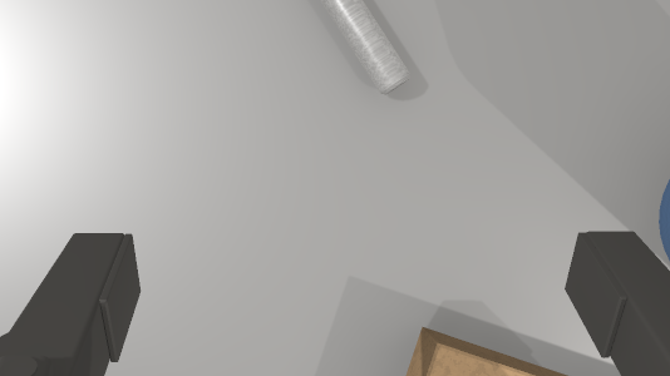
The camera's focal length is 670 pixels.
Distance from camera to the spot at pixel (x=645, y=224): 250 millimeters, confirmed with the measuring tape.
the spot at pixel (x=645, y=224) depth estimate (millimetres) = 250
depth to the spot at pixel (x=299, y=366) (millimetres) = 242
